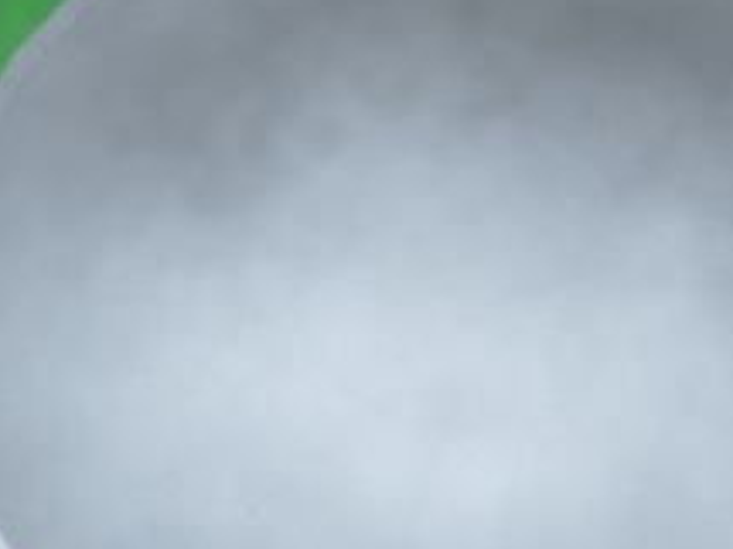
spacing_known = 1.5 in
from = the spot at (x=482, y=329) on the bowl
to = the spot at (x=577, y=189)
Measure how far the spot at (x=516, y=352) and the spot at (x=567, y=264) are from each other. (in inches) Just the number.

0.9

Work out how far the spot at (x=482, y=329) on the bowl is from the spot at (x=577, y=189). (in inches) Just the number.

1.5

